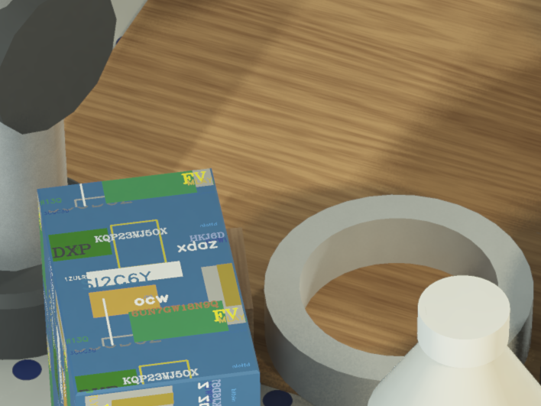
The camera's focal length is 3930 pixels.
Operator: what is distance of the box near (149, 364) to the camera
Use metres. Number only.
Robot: 1.27
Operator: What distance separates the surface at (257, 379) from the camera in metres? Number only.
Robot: 1.27
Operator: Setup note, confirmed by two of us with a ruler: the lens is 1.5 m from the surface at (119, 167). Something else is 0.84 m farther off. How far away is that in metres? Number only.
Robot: 2.34
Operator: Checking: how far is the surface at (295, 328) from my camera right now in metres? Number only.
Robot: 1.4
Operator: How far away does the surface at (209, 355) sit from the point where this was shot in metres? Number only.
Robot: 1.2
